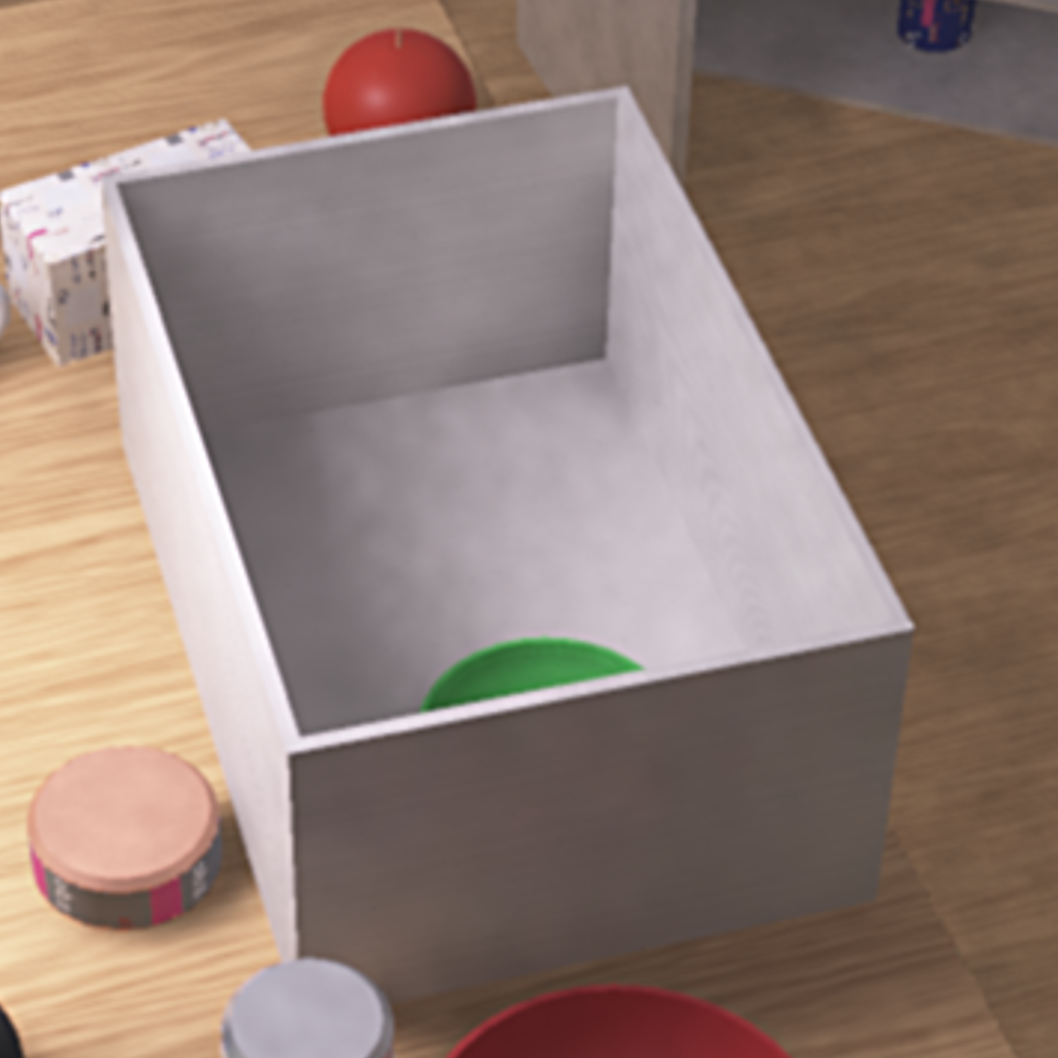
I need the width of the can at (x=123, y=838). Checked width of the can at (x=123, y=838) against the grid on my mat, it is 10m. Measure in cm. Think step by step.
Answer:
10m can't be right, so I'll go by the picture.
Distance ~ 148.0 cm
Endpoints: (28, 837), (219, 837)
Span in the image = 219 - 28 = 191 px
Focal length ~ 3390 px
Actual span = distance * span in the image / focal length = 148.0 * 191 / 3390 = 8.3 cm
